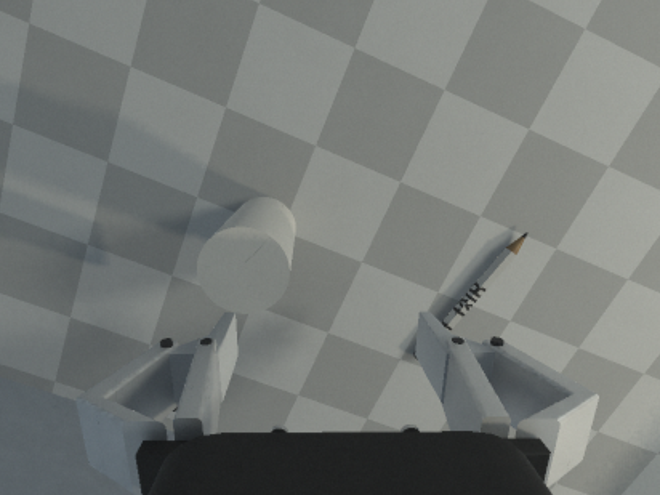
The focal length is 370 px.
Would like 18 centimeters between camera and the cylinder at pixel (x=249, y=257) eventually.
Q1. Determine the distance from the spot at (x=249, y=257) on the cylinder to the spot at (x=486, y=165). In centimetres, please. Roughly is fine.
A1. 14 centimeters

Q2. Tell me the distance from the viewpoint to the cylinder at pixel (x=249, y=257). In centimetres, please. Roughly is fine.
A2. 14 centimeters

